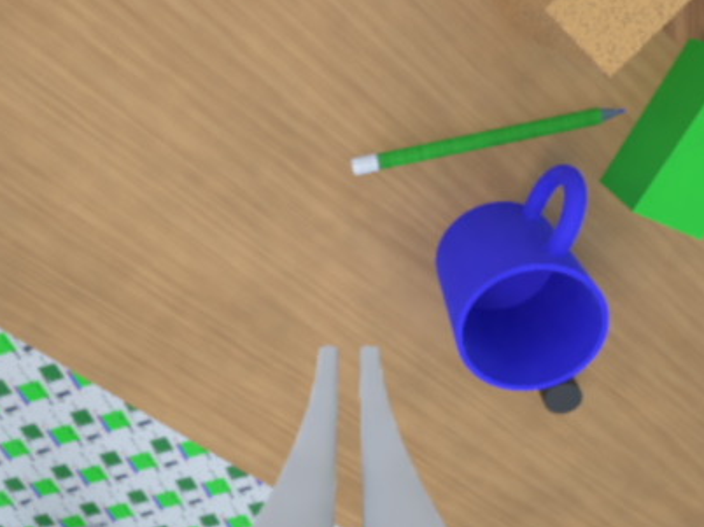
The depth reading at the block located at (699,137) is 28 cm.
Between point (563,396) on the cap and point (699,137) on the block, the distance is 17.6 cm.
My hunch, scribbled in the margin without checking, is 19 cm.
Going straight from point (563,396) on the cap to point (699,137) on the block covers 17.6 cm.
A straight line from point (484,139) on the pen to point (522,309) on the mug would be 10.8 cm long.
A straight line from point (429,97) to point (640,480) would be 32.4 cm long.
